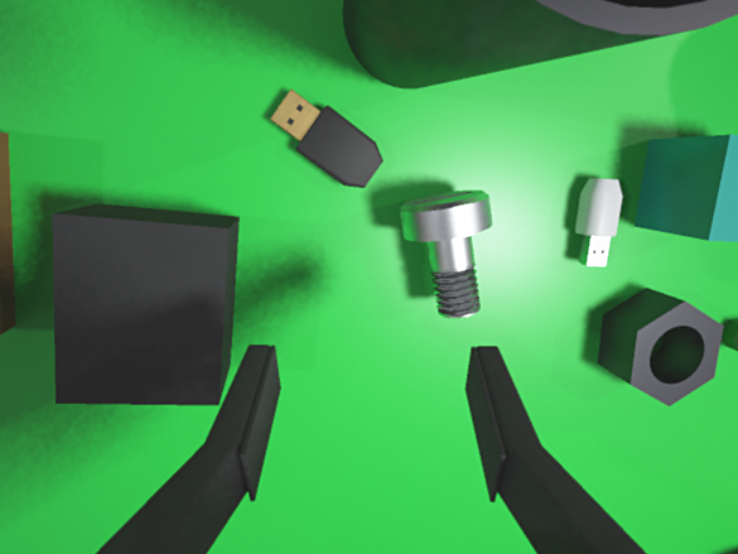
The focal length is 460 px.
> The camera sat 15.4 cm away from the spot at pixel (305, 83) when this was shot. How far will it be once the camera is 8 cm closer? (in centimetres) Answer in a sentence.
That comes to 7.4 cm.
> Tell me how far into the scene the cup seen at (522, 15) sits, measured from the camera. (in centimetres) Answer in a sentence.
The depth is 5.7 cm.
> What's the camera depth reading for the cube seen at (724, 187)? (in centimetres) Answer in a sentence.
That's 15.1 cm.
